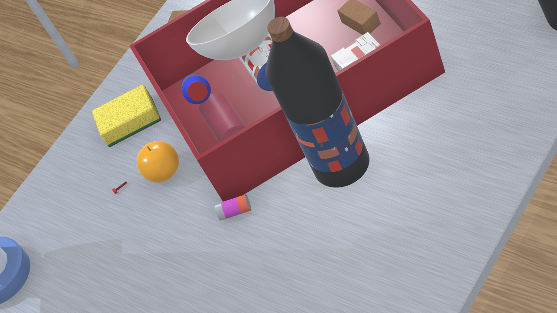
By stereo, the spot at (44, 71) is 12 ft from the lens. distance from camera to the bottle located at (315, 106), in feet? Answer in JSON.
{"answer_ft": 5.1}

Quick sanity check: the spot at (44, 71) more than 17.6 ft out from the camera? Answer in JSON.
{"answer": false}

